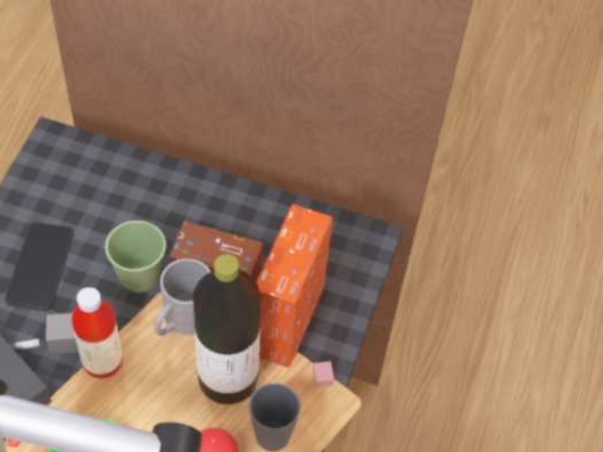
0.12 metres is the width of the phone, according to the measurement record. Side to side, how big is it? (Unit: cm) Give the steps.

Actual span ~ 12.0 cm (given)
Answer: 12.0 cm
